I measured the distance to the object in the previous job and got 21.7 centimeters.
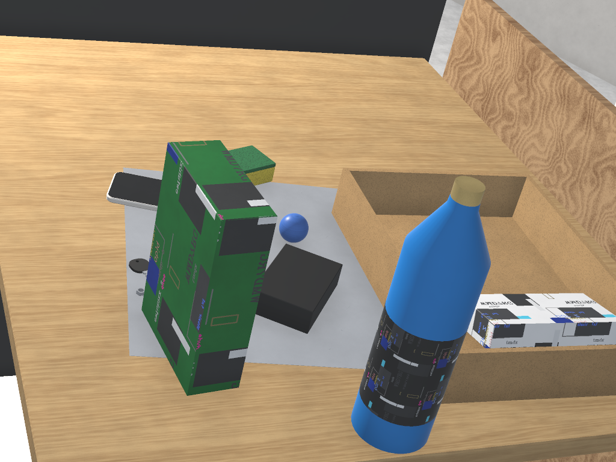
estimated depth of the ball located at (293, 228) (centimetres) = 142.5
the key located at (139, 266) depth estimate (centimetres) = 132.6
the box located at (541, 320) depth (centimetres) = 130.6
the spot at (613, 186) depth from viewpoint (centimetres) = 169.4
